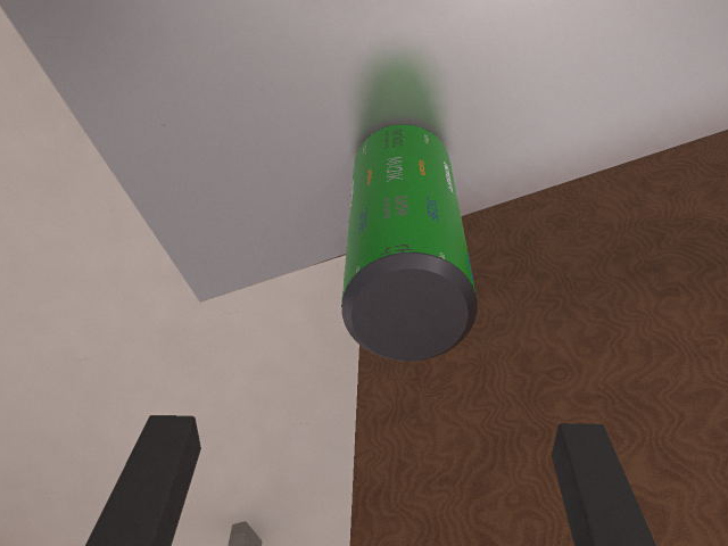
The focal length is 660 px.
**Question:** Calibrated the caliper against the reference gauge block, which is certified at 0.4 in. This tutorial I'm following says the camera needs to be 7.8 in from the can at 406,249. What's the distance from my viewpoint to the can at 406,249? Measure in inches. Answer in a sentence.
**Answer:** The camera sees the can at 406,249 at a depth of 9.6 in.

